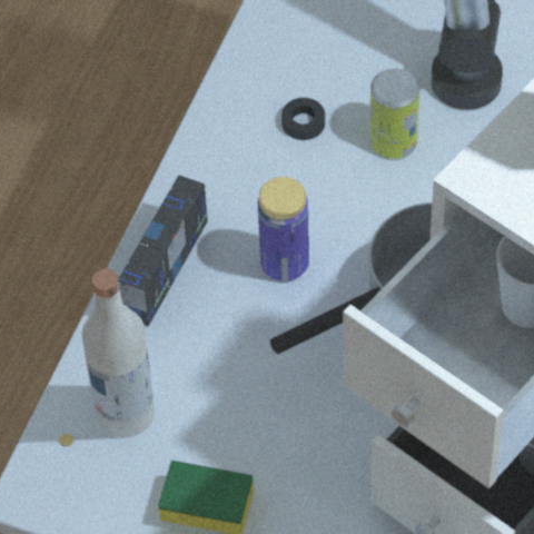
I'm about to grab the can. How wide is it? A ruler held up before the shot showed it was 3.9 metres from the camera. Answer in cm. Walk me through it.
Distance = 390.0 cm, as given
Edges: (371, 112), (419, 114)
Apparent span = √((419 − 371)² + (114 − 112)²) = 48 px
Focal length ≈ 2370 px
Real span = distance × apparent span / focal length = 390.0 × 48 / 2370 = 7.9 cm
